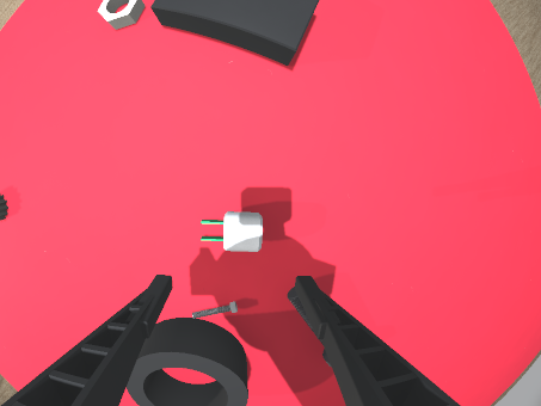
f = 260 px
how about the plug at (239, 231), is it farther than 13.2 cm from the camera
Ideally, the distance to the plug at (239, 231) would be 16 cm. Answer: Yes
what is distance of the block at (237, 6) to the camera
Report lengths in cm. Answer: 14.1
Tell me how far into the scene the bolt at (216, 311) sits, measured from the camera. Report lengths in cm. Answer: 20.2
